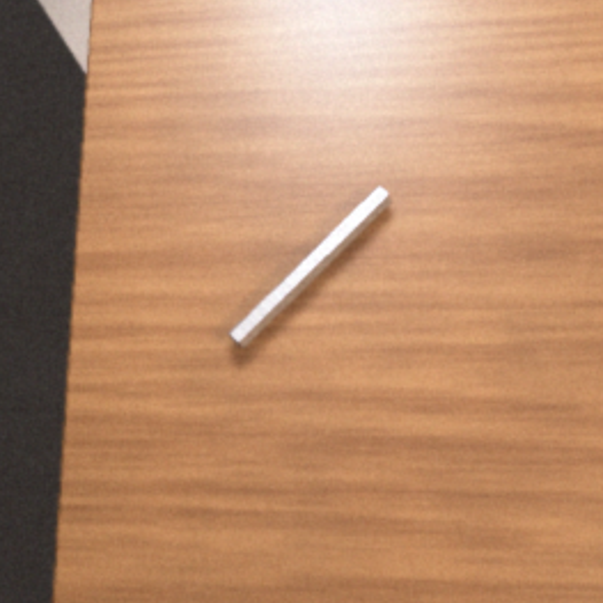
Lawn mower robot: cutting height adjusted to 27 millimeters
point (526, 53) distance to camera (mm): 300
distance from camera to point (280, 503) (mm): 254
